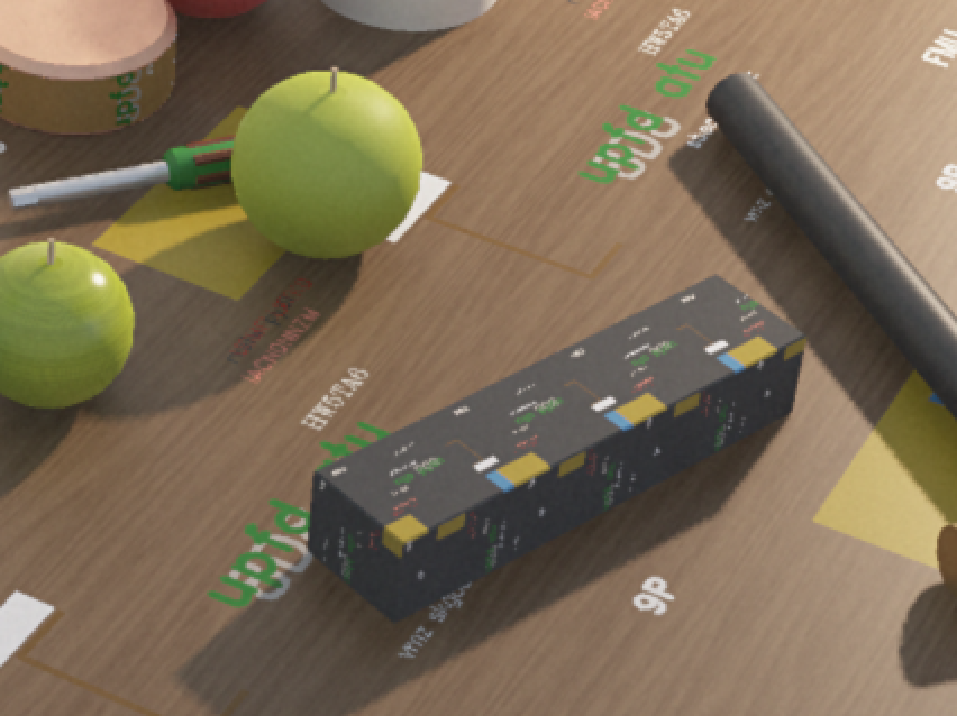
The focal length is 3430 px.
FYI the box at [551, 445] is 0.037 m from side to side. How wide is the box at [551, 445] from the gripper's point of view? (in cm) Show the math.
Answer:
Physical span = 3.7 cm, as given
There's nothing to calculate: the width is 3.7 cm.
